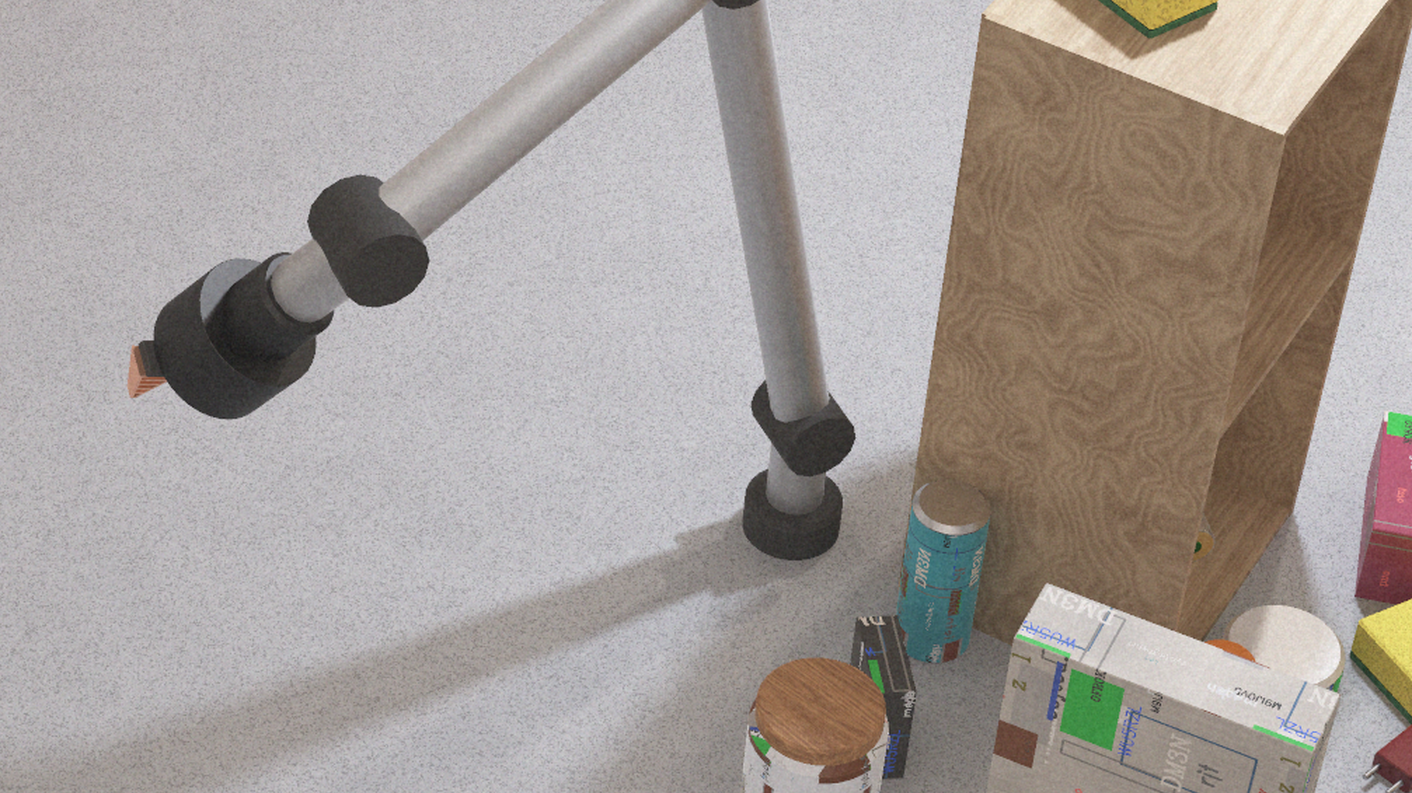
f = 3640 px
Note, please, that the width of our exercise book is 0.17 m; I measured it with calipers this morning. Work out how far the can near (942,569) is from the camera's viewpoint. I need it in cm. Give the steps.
True size: about 5.2 cm
Endpoints: (903, 565), (979, 577)
Size in pixels = sqrt((979 - 903)^2 + (577 - 565)^2) = 77 px
Depth = focal length * true size / size in pixels = 3640 * 5.2 / 77 = 245.8 cm
